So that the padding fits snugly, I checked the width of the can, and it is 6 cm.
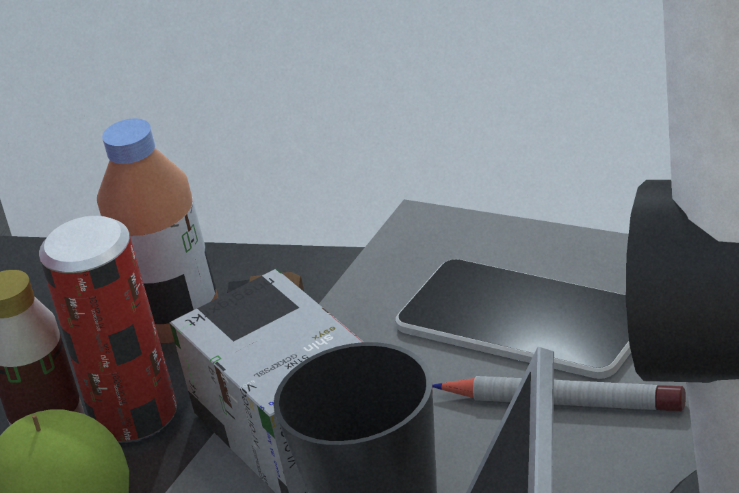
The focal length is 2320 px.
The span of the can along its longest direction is 16 cm.
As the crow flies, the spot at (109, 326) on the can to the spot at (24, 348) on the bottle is 7 cm.
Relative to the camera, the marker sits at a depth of 152 cm.
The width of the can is 6 cm.
